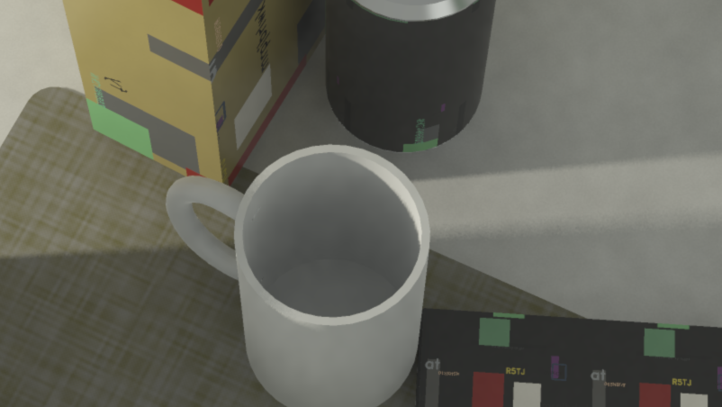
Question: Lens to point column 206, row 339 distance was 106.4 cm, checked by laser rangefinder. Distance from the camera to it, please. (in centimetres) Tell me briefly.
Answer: 106.4 centimetres.

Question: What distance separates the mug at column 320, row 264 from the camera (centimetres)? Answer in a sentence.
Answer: The camera is 107.6 centimetres from the mug at column 320, row 264.

